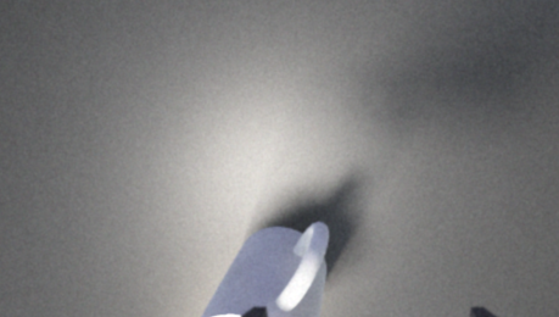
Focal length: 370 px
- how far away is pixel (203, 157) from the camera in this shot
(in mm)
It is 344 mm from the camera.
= 344
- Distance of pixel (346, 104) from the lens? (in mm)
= 304
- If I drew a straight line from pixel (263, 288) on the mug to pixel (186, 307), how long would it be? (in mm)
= 195
